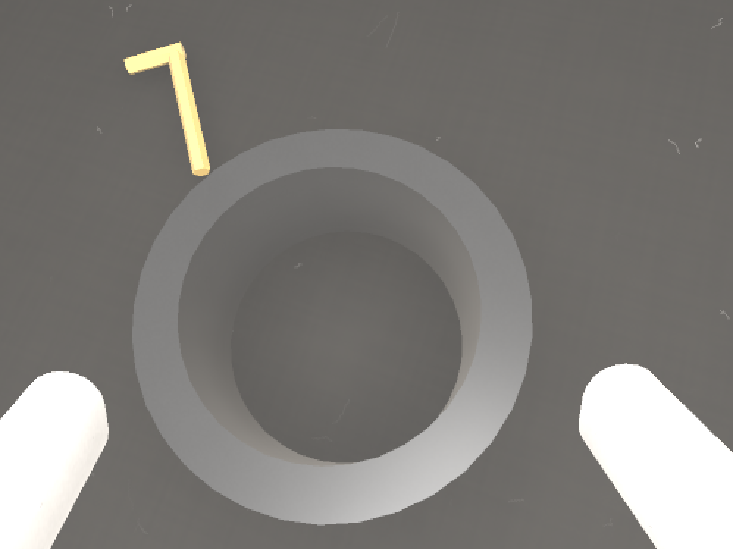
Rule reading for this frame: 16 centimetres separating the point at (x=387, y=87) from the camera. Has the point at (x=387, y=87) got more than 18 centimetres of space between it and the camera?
No
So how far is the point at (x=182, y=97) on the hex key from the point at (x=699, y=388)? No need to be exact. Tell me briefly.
It comes to 15 centimetres.
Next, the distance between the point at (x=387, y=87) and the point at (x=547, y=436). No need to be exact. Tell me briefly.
10 centimetres
